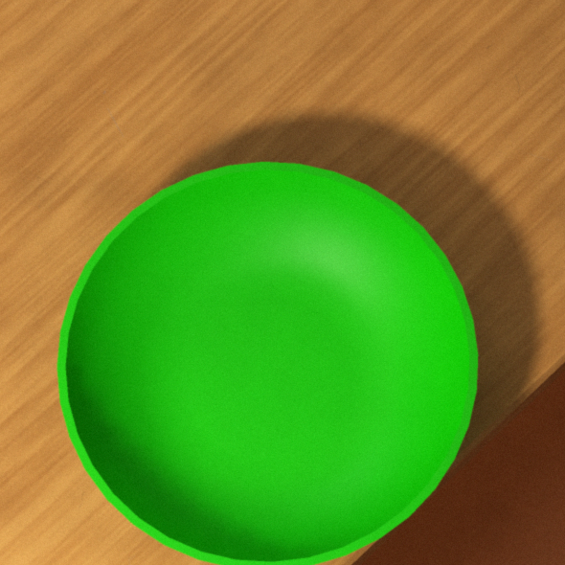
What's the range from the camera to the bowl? 68.7 centimeters
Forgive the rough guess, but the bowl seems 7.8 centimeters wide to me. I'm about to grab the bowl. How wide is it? 14.5 centimeters
